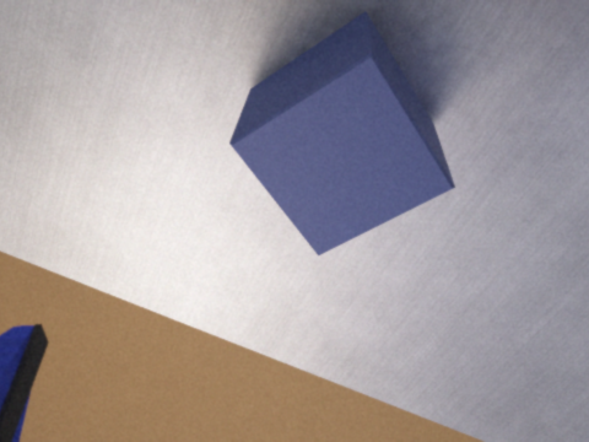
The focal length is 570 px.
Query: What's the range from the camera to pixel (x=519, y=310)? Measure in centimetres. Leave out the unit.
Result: 20.5
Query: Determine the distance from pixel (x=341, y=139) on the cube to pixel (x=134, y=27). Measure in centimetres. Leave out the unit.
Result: 7.2
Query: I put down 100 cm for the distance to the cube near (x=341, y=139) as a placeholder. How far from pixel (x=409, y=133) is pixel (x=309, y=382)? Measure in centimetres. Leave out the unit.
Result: 133.5
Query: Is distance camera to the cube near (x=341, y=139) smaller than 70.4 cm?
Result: yes
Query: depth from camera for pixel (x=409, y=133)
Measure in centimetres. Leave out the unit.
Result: 13
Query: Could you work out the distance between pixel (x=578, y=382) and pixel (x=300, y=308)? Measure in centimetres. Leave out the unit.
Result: 11.1
